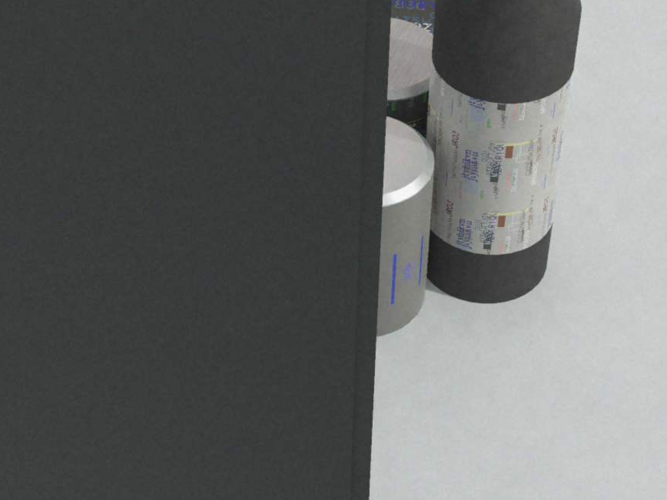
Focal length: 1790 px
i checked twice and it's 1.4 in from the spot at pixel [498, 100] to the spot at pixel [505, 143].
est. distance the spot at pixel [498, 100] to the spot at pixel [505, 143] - 1.4 in
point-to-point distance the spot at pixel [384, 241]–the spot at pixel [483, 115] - 4.1 in
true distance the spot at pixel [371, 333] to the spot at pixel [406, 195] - 22.1 in
